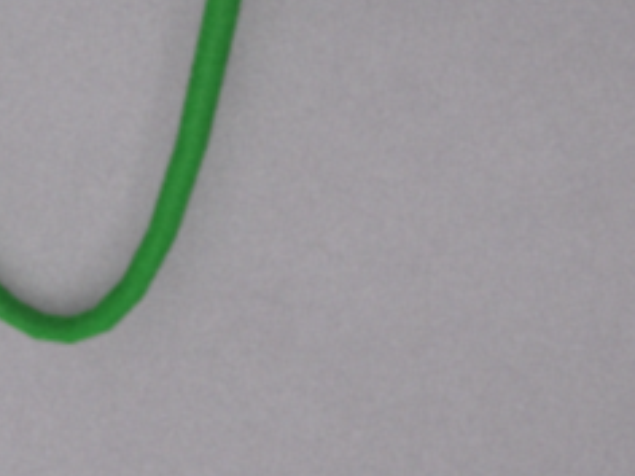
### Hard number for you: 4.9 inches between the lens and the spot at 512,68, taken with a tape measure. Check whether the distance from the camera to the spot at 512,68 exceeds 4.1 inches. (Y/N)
Y

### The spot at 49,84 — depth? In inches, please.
5.6 inches

